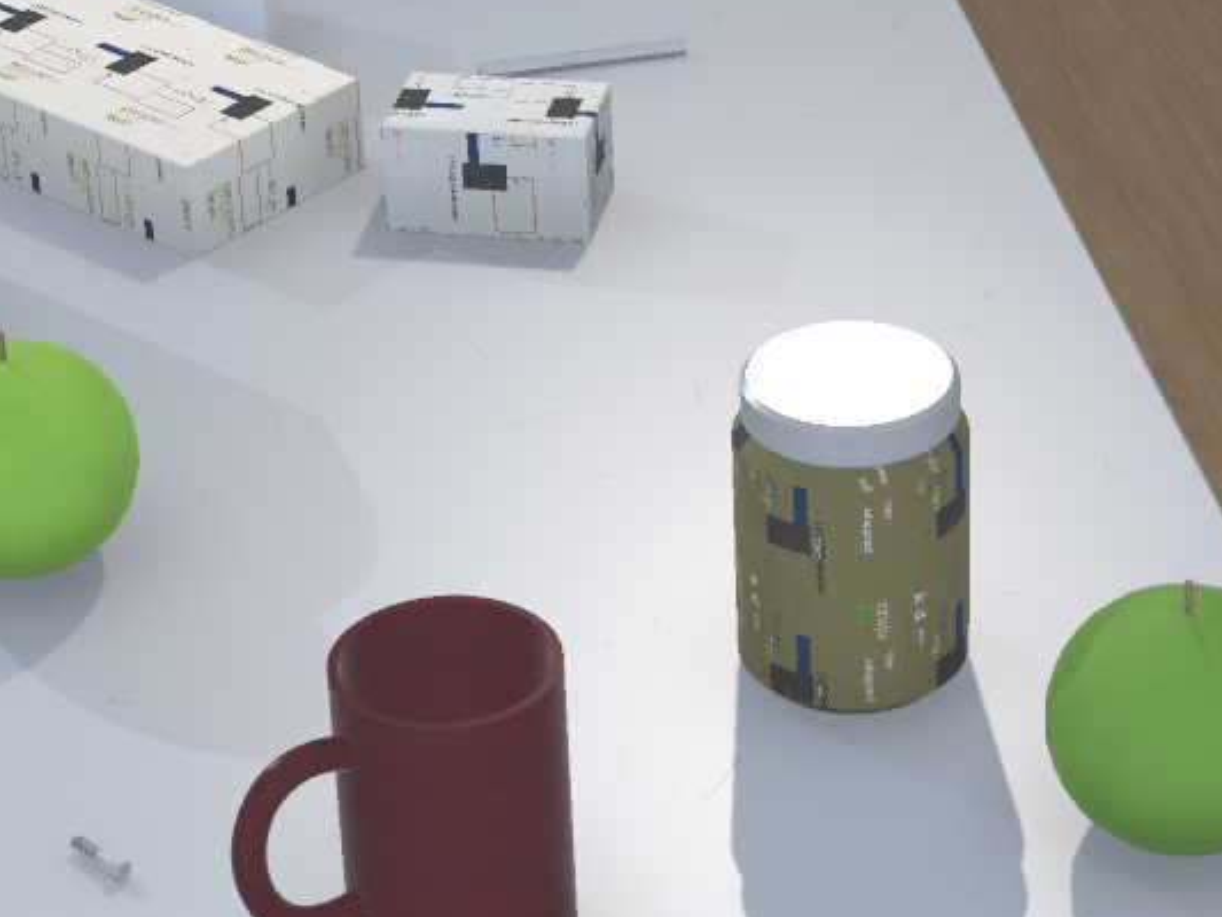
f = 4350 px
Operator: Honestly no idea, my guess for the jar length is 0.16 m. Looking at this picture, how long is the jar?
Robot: Approximately 0.12 m.
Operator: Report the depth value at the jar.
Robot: 1.29 m, roughly.
